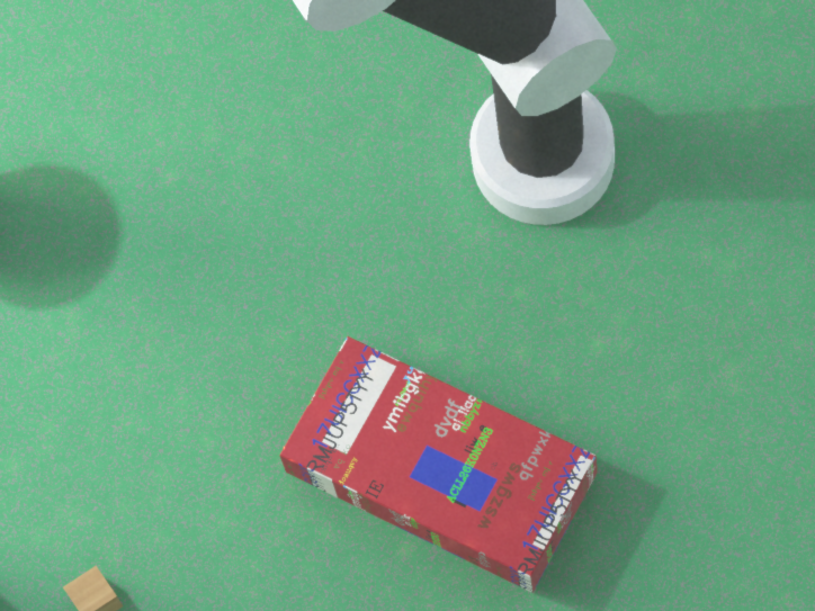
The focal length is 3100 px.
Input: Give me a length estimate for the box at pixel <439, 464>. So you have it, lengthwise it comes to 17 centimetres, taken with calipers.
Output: 17 centimetres.
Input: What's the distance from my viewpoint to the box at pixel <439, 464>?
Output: 181 centimetres from the camera.
